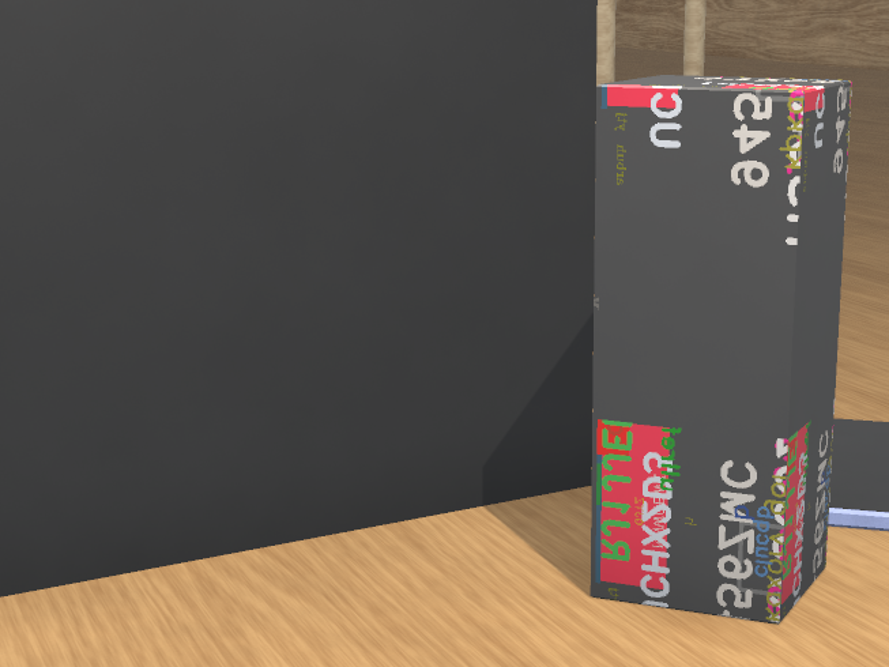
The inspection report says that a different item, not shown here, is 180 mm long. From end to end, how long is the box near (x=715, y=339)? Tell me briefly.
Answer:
I'd say 187 mm.
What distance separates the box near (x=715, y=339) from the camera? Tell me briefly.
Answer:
Looks like 597 mm.
